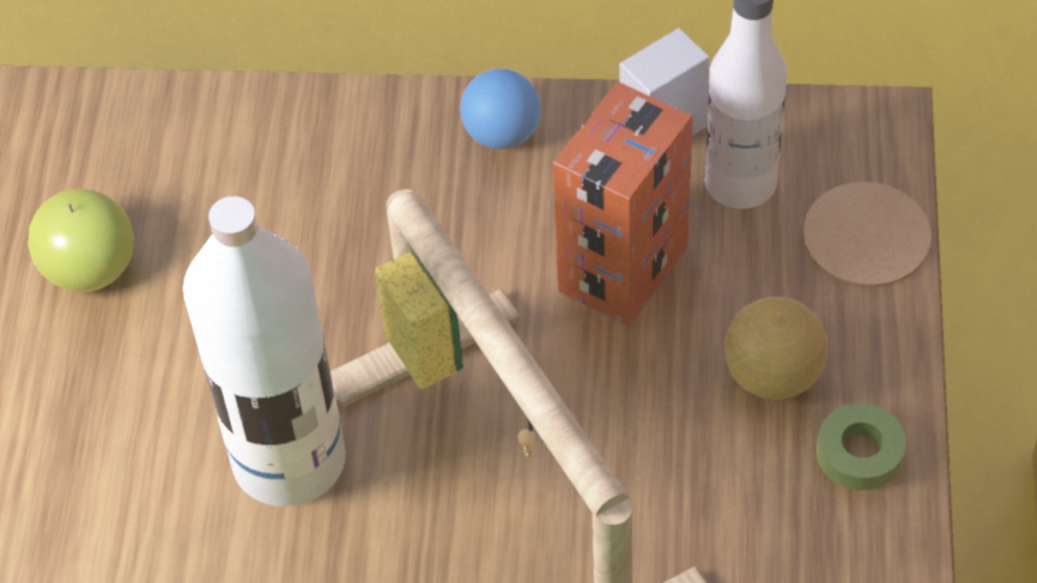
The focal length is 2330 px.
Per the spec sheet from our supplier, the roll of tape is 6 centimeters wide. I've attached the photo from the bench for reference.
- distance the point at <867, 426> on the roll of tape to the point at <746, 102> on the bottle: 25 centimeters
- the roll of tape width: 6 centimeters
